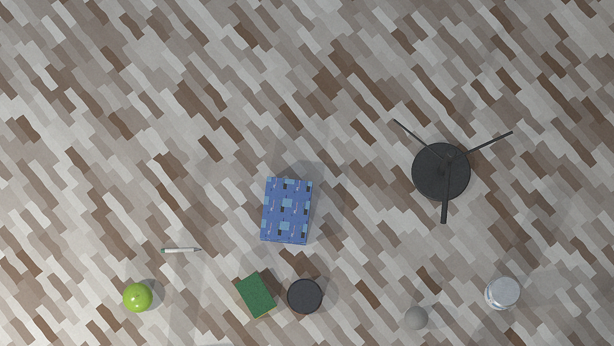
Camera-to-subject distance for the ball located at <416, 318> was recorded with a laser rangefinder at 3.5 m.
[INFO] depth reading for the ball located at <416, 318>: 3.5 m
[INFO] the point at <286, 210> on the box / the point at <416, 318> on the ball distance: 0.4 m
